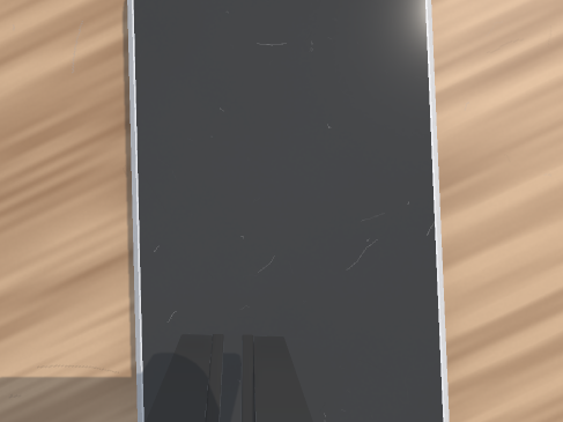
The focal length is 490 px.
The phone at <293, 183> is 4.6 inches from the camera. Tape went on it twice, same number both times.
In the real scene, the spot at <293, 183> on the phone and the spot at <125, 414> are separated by 2.9 inches, point to point.
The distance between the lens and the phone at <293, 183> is 4.6 inches.
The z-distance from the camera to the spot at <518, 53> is 5 inches.
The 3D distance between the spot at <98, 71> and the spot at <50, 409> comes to 3.5 inches.
